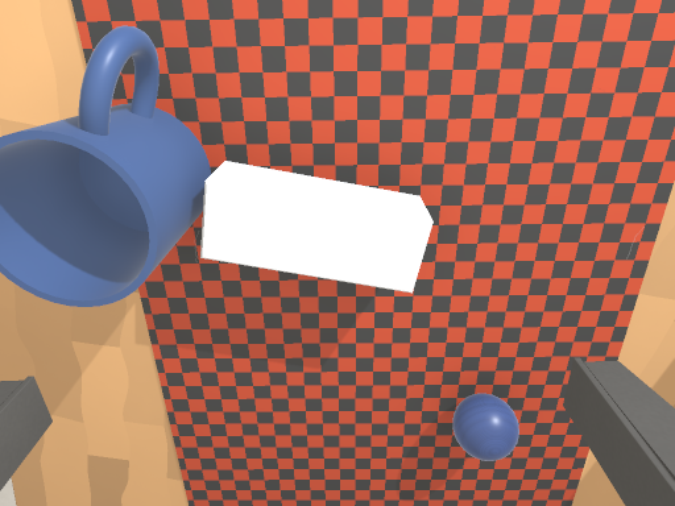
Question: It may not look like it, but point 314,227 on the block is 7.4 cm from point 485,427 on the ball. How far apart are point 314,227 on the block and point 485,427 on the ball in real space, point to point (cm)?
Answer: 7.4 centimetres

